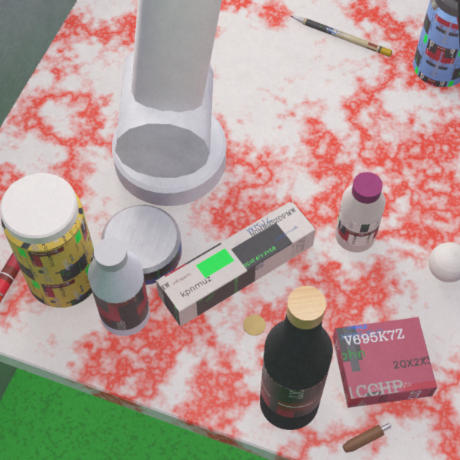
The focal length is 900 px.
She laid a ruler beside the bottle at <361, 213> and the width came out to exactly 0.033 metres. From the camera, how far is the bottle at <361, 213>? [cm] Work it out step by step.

Actual span ≈ 3.3 cm (from the question)
Endpoints: (340, 206), (381, 217)
Span in the image = √((381 - 340)² + (217 - 206)²) = 42 px
Distance from the camera = focal length · actual span / span in the image = 900 · 3.3 / 42 = 70.7 cm
